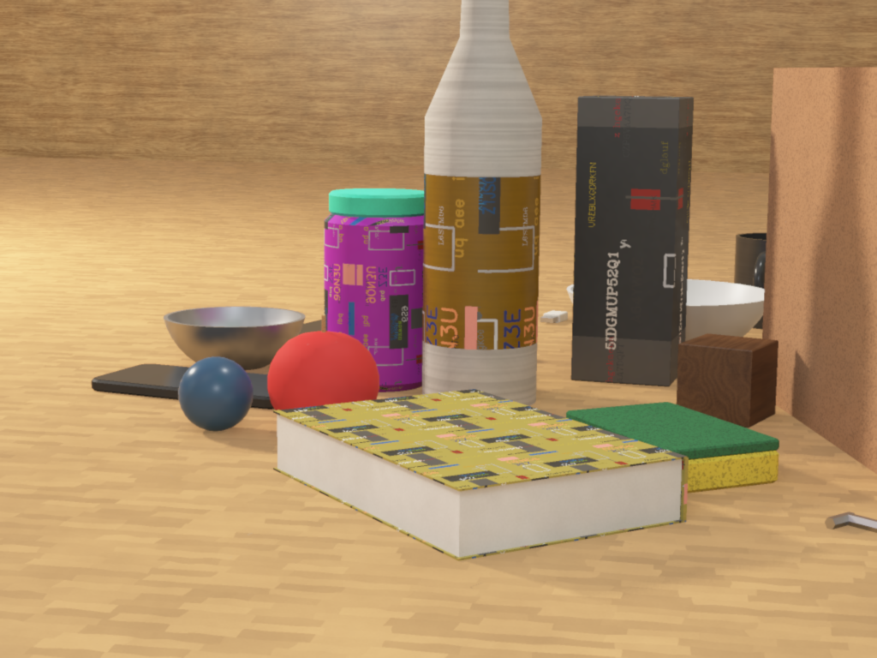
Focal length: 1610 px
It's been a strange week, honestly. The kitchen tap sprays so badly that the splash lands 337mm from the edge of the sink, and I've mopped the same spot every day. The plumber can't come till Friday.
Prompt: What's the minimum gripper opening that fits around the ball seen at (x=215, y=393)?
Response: 44mm

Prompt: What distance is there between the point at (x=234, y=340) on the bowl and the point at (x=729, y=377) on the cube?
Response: 353mm

